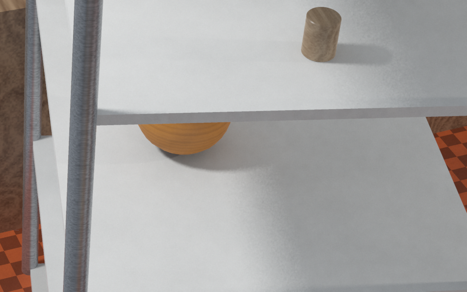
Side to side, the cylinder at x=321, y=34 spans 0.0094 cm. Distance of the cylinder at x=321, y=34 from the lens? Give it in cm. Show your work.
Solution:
0.0094 cm can't be right, so I'll go by the picture.
Physical span ≈ 1.8 cm
Edge pixels: (303, 31), (338, 37)
Span in the image = √((338 − 303)² + (37 − 31)²) = 36 px
Focal length ≈ 1510 px
Depth = focal length × physical span ÷ span in the image = 1510 × 1.8 ÷ 36 = 75.5 cm
